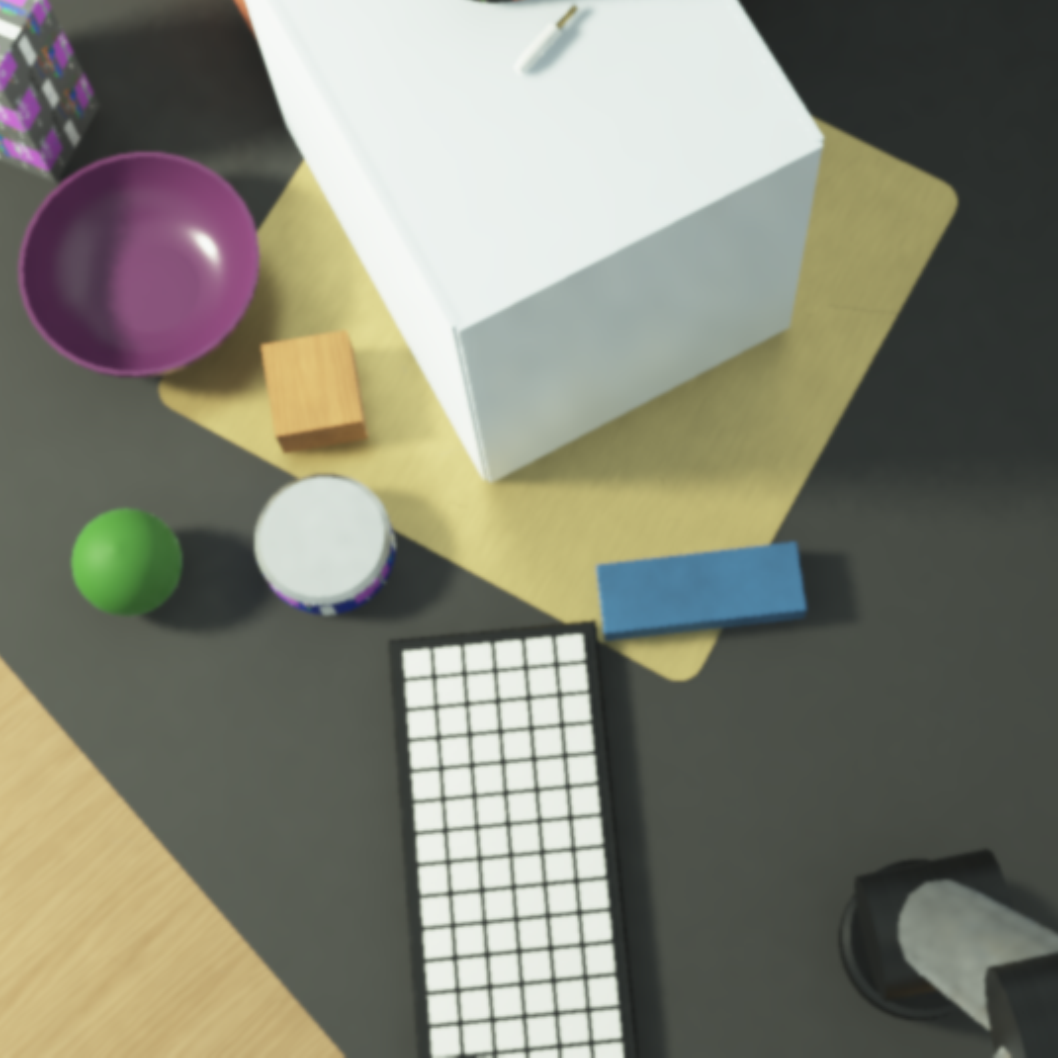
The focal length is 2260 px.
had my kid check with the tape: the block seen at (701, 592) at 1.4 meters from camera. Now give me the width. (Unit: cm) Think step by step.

Depth: about 140.0 cm (given)
Opposite edges: (697, 554), (705, 627)
Size in the image = sqrt((705 - 697)^2 + (627 - 554)^2) = 73 px
True size = depth * size in the image / focal length = 140.0 * 73 / 2260 = 4.5 cm
